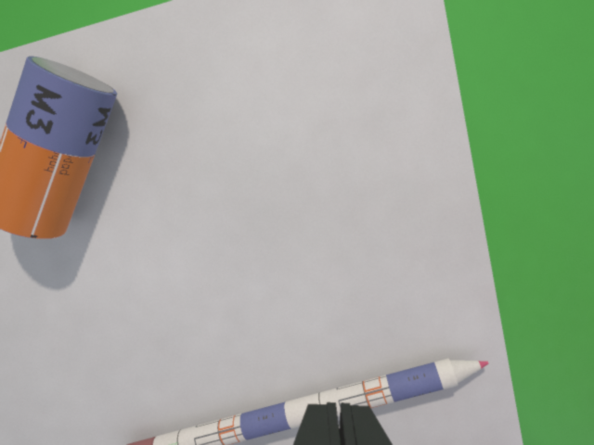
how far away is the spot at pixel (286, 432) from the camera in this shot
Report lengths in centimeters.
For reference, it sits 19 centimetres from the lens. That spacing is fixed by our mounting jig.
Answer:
19 centimetres
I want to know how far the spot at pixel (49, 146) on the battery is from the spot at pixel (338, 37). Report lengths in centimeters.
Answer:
9.2 centimetres
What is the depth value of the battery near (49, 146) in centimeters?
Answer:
14.6 centimetres
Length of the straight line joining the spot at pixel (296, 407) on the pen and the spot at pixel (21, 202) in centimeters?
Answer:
11.2 centimetres
